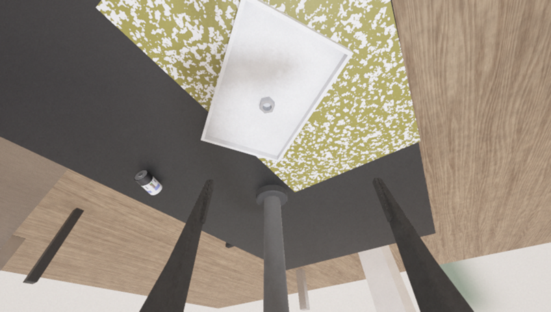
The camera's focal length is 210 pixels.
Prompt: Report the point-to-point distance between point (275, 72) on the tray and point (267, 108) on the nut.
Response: ~0.068m

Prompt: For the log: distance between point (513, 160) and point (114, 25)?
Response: ~2.48m

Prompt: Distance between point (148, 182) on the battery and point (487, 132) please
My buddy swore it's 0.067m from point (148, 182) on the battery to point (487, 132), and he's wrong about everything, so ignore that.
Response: ~1.967m

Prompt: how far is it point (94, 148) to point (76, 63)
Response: ~0.198m

